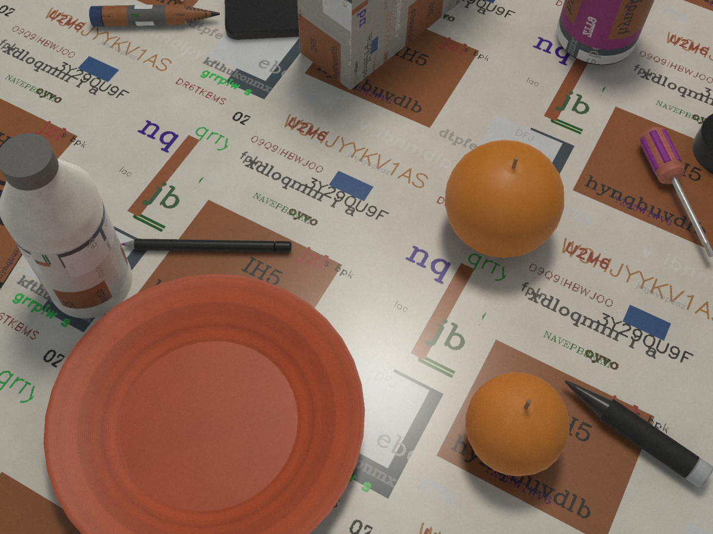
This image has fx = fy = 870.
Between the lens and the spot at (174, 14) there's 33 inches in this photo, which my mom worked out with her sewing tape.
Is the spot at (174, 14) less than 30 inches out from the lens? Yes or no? No
